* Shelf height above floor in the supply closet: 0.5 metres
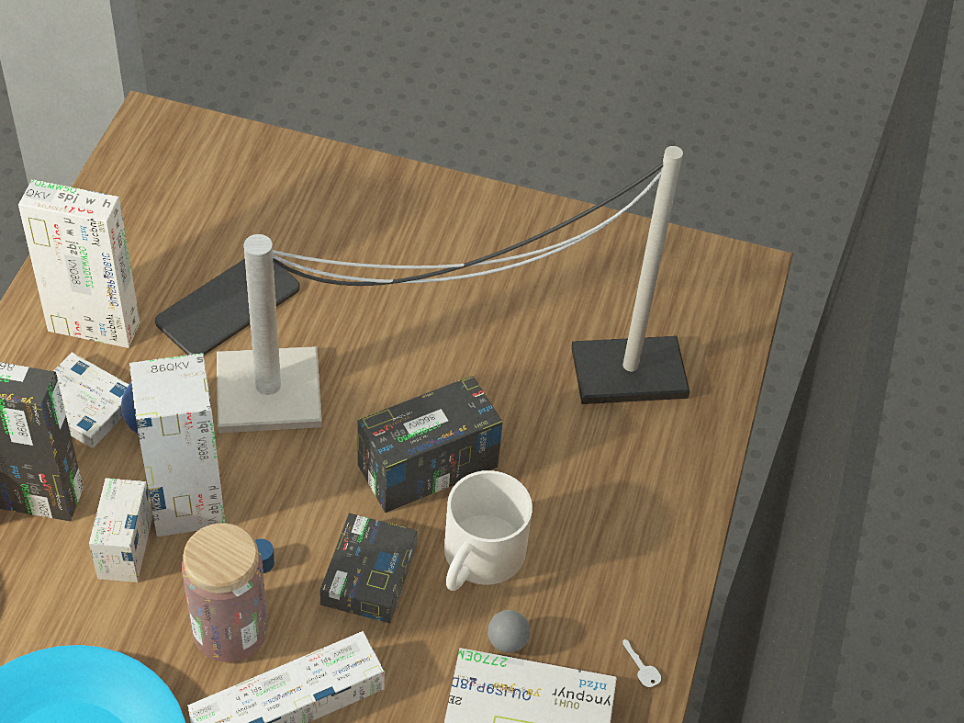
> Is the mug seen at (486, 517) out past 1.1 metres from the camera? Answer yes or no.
yes
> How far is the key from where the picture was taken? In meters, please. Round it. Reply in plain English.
Around 1.6 metres.
